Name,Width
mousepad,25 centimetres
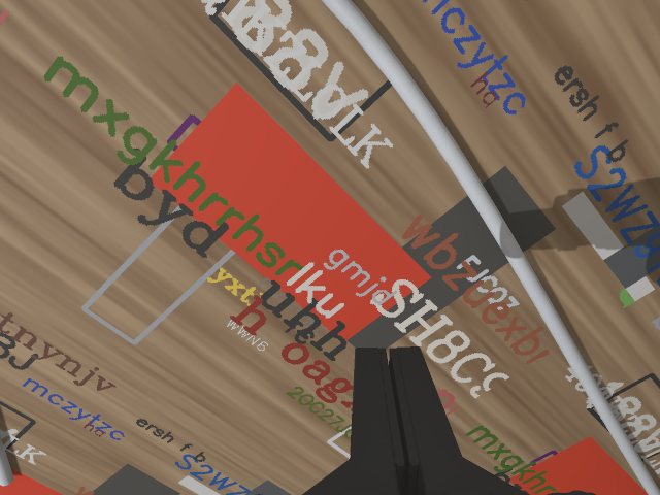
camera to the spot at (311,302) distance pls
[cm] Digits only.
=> 16.7
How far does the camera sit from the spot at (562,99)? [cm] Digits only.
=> 13.3
